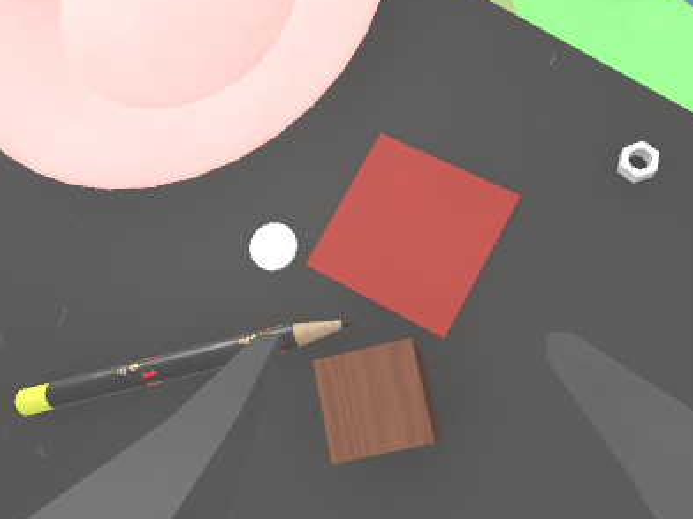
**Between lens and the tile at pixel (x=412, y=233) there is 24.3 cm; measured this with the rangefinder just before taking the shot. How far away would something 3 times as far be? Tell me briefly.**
Going by the figure you gave, it's 72.9 cm.

